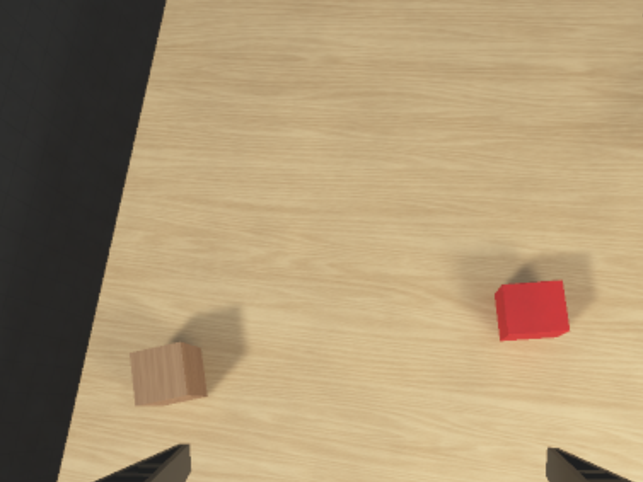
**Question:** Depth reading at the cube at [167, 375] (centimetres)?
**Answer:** Roughly 36.3 centimetres

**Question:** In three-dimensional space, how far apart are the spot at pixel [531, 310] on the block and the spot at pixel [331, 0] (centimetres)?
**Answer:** Roughly 32.6 centimetres

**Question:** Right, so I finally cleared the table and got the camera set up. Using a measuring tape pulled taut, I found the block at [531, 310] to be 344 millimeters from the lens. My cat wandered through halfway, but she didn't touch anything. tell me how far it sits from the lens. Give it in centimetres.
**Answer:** 34.4 centimetres

